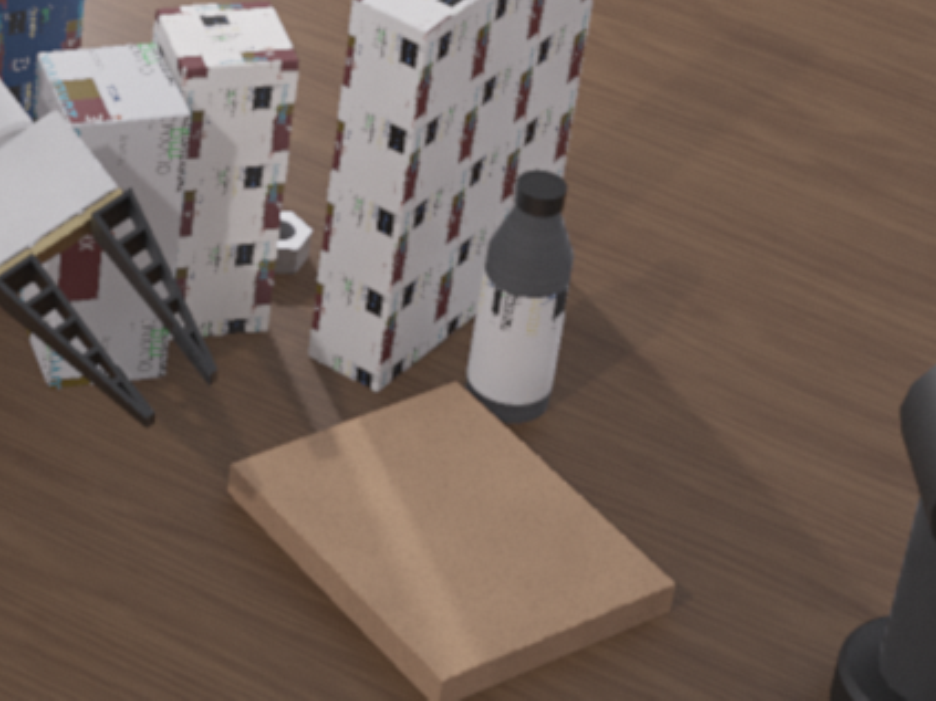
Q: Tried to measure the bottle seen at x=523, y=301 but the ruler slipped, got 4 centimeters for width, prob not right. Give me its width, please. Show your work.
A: Distance ≈ 212.4 cm
Edges: (480, 289), (565, 303)
Size in the image = √((565 - 480)² + (303 - 289)²) = 86 px
Focal length ≈ 3580 px
Actual size = distance · size in the image / focal length = 212.4 · 86 / 3580 = 5.1 cm
